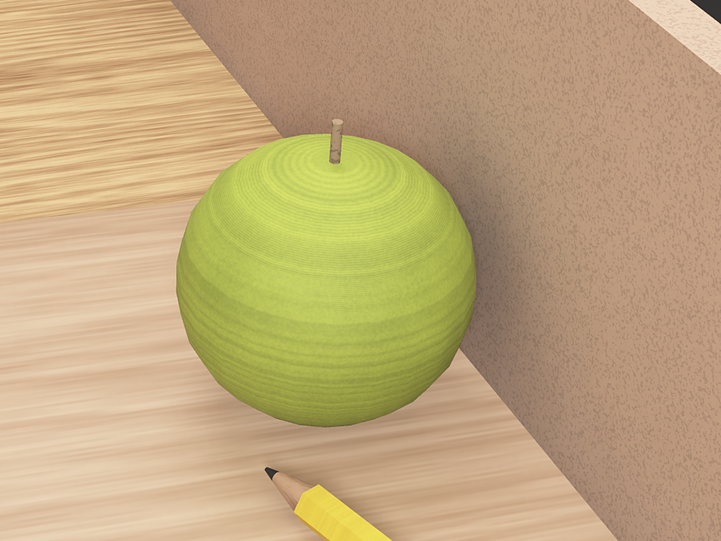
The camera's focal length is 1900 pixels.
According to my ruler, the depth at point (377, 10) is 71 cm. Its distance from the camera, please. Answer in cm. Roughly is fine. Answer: 71 cm.
